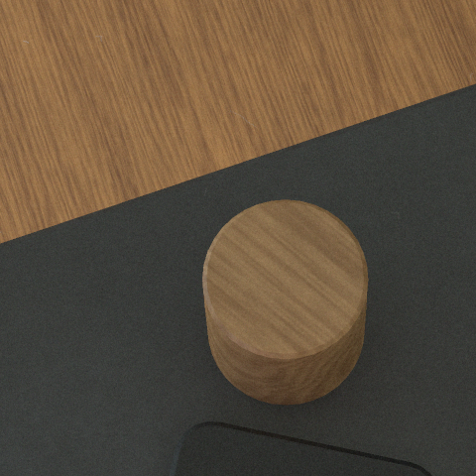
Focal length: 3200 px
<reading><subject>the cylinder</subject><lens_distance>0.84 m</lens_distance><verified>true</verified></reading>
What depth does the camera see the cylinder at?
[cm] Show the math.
Depth = 84.0 cm (as stated)
So the depth is 84.0 cm.
